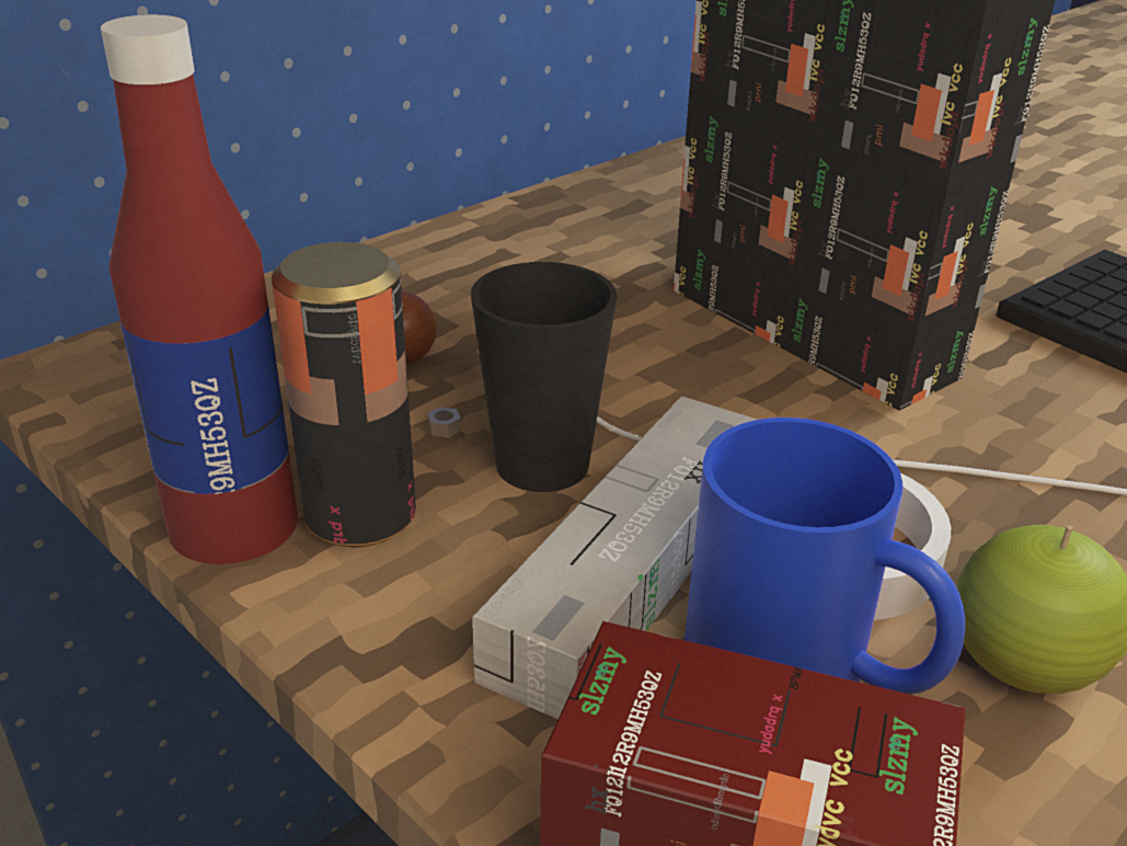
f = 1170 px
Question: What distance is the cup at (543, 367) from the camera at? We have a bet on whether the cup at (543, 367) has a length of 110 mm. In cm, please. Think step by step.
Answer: True size ≈ 11.4 cm
Endpoints: (544, 262), (544, 491)
Apparent size = 491 − 262 = 229 px
Depth = focal length × true size ÷ apparent size = 1170 × 11.4 ÷ 229 = 58.2 cm
